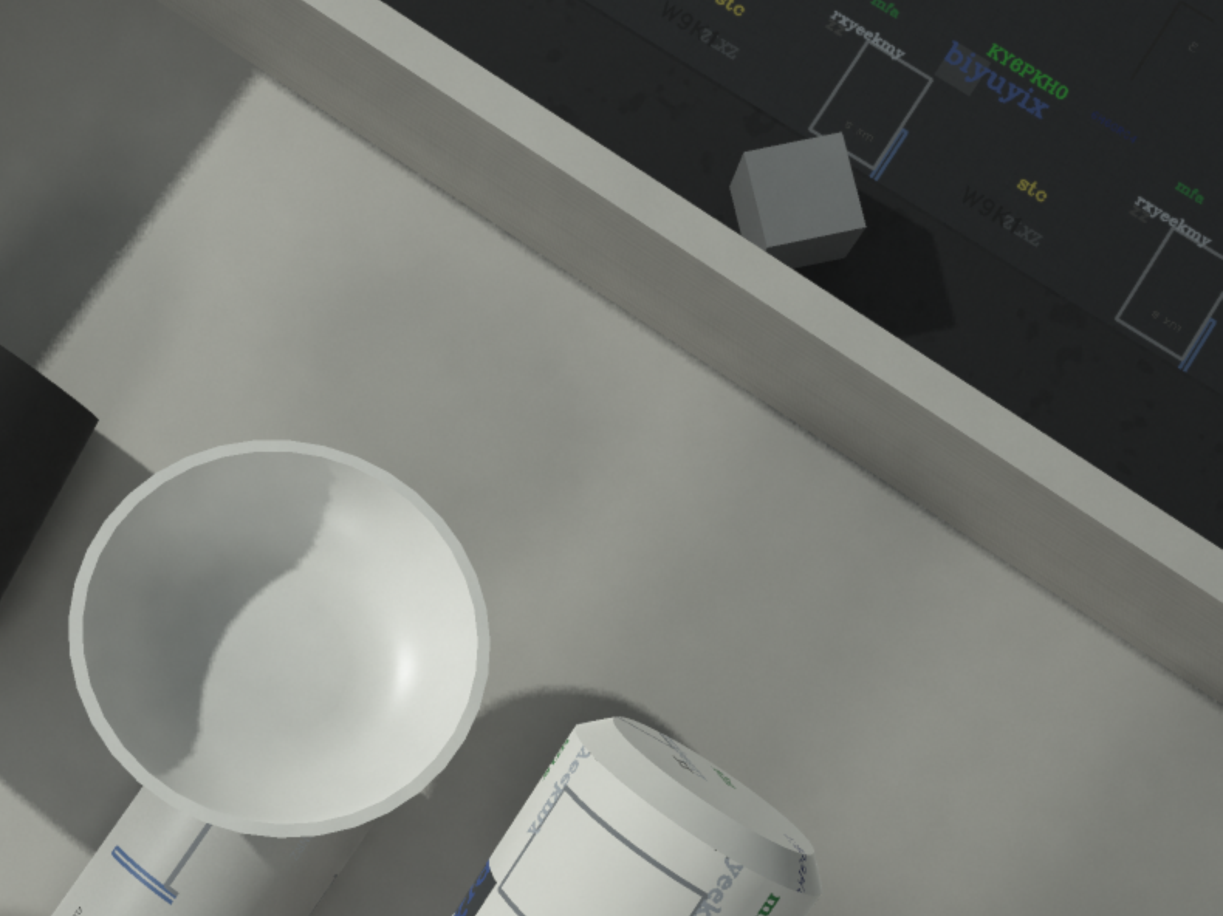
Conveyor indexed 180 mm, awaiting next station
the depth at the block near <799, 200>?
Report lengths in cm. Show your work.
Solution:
Physical span: about 3.3 cm
Edge pixels: (737, 217), (857, 191)
Span in the image = sqrt((857 - 737)^2 + (217 - 191)^2) = 123 px
Focal length: about 1740 px
Depth = focal length * physical span / span in the image = 1740 * 3.3 / 123 = 46.7 cm
